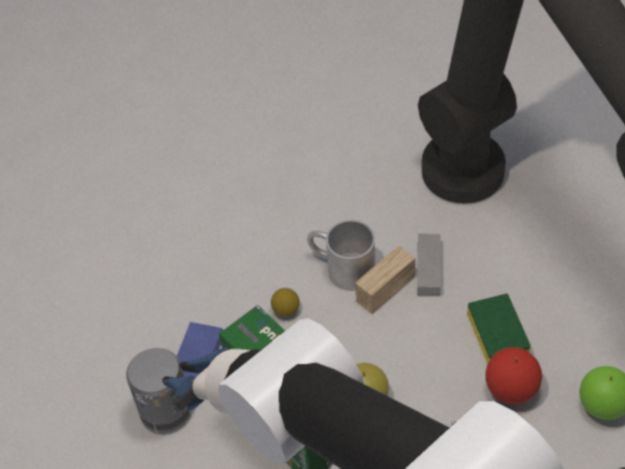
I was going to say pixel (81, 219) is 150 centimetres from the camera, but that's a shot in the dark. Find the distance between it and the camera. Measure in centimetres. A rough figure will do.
About 184 centimetres from the camera.
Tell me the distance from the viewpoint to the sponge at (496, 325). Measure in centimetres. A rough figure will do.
Depth: 164 centimetres.
